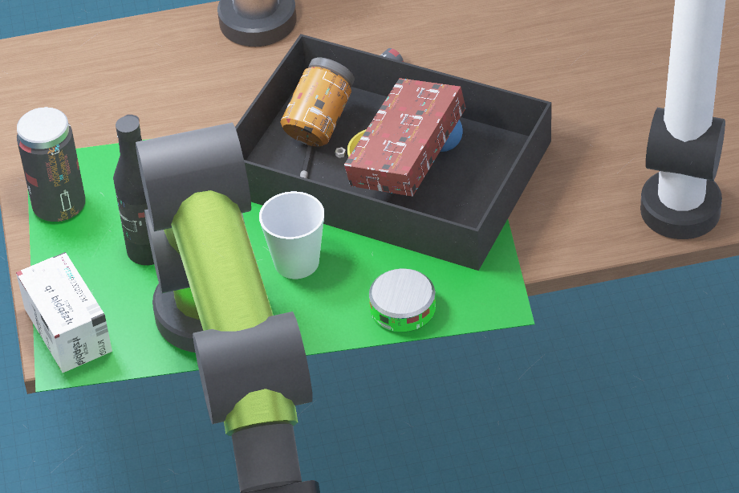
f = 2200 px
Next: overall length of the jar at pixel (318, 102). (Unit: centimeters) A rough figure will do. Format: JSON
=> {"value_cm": 12}
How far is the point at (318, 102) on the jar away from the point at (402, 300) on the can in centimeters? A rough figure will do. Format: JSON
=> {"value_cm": 34}
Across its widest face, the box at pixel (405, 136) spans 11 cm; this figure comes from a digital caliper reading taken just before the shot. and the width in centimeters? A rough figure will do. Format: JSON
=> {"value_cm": 11}
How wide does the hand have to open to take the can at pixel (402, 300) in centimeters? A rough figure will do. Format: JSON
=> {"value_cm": 9}
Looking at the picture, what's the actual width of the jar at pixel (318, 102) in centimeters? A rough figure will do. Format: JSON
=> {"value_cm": 7}
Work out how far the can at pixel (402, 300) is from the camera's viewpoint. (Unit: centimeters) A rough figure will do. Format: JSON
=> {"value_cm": 299}
